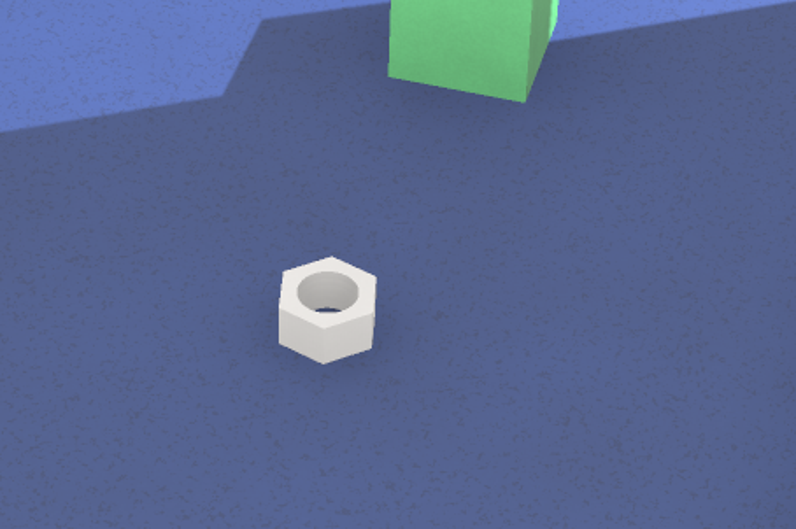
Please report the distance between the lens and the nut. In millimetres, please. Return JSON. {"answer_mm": 614}
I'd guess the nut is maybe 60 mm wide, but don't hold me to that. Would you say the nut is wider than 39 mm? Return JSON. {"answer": false}
